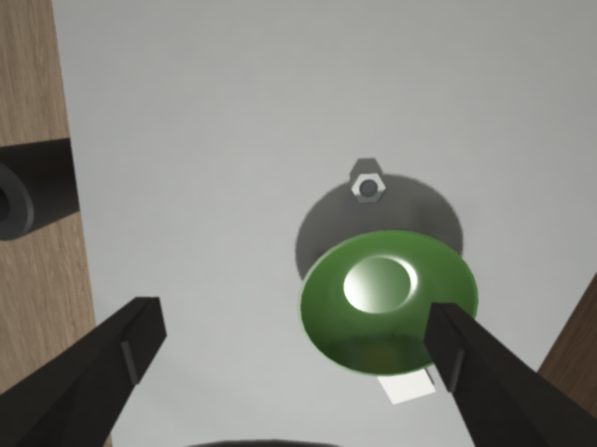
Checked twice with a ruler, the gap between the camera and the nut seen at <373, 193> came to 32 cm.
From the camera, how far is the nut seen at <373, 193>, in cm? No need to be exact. 32
